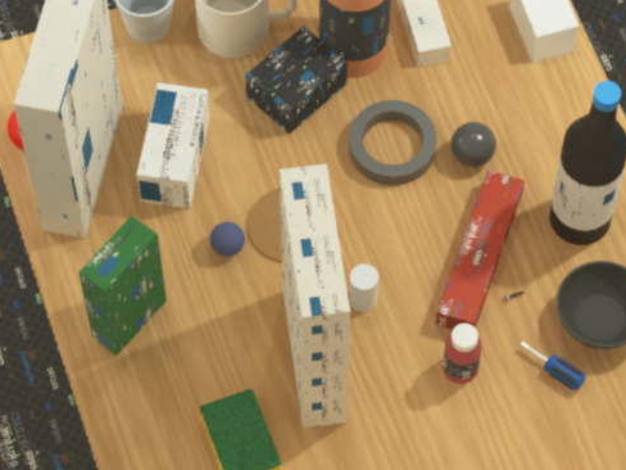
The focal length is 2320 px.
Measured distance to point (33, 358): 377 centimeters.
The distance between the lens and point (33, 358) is 377 centimeters.
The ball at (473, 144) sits 283 centimeters from the camera.
